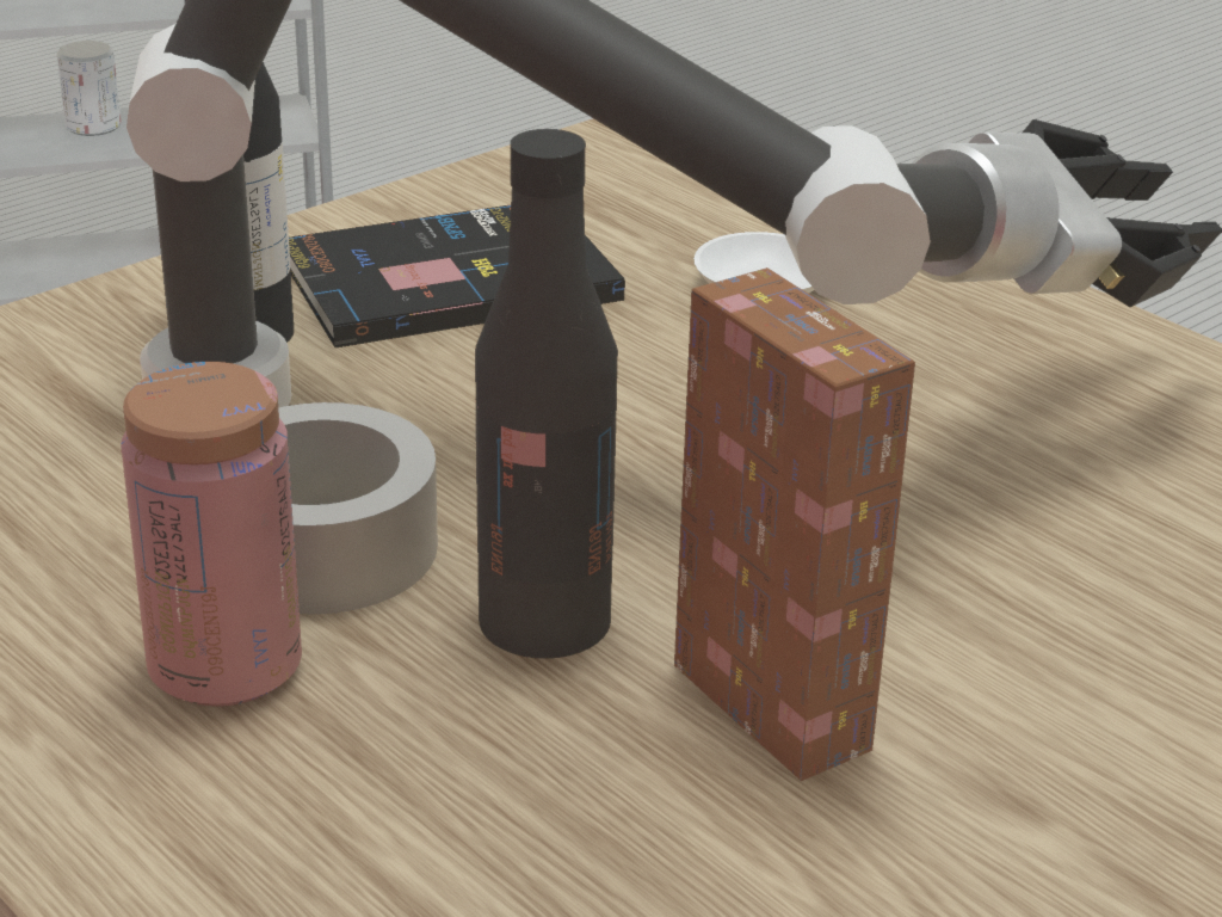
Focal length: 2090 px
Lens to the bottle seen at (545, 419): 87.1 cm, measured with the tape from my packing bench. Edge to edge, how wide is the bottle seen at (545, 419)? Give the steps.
Distance ≈ 87.1 cm (your figure)
Edges: (475, 394), (616, 394)
Apparent size = 616 - 475 = 141 px
Real size = distance * apparent size / focal length = 87.1 * 141 / 2090 = 5.9 cm
